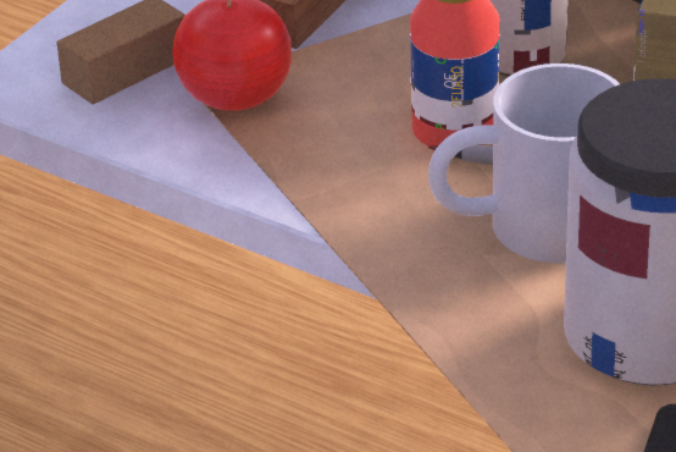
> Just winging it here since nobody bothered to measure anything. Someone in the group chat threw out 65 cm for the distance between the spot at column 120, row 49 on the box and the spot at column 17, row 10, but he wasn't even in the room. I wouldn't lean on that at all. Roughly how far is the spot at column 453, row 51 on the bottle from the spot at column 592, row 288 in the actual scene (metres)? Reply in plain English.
I get 0.2 metres.
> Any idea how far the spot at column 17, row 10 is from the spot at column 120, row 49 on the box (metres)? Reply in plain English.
I'd say 1.25 metres.
